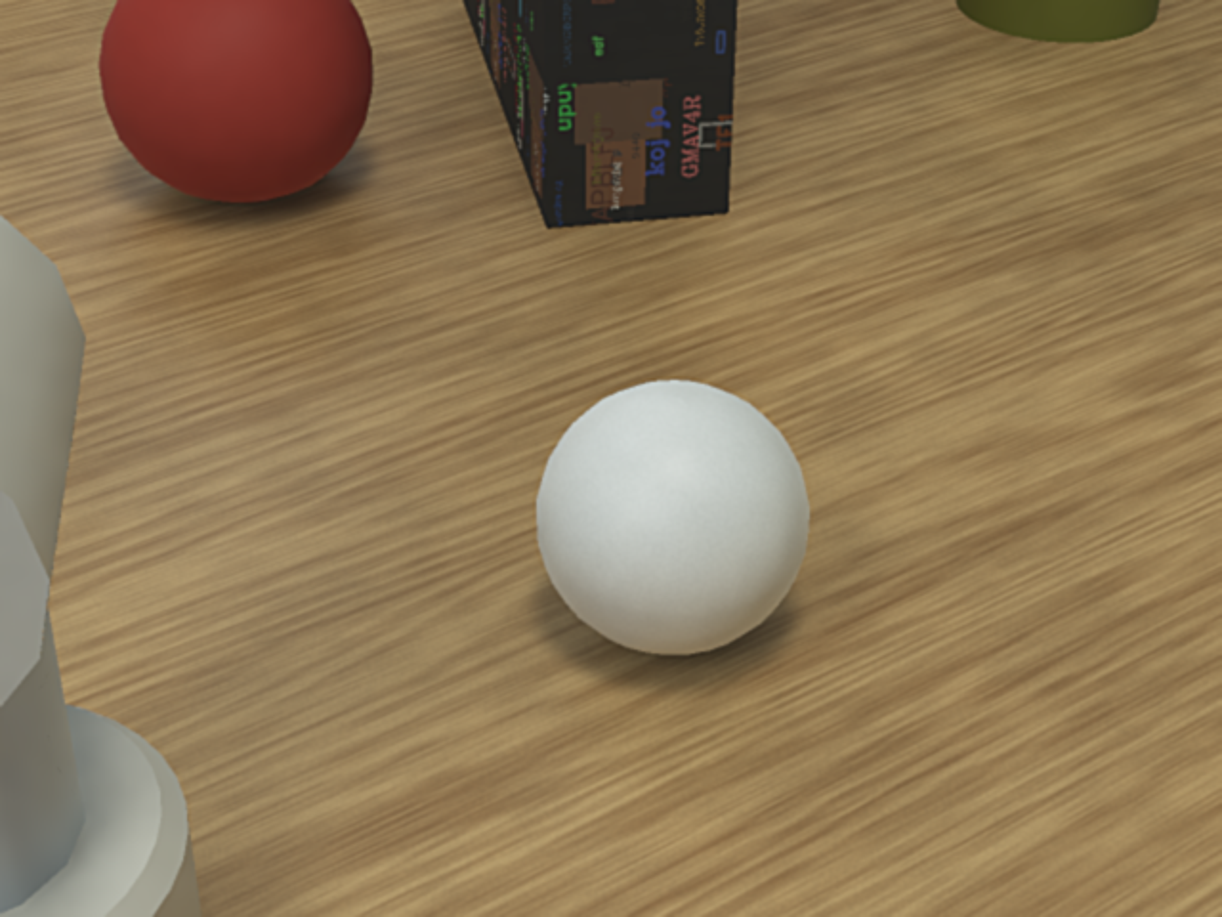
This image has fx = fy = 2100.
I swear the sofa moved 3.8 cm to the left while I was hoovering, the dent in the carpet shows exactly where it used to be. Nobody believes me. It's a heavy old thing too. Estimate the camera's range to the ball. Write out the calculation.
Physical span ≈ 5.5 cm
Edges: (537, 517), (808, 517)
Apparent span = 808 − 537 = 271 px
Distance = focal length × physical span ÷ apparent span = 2100 × 5.5 ÷ 271 = 42.6 cm
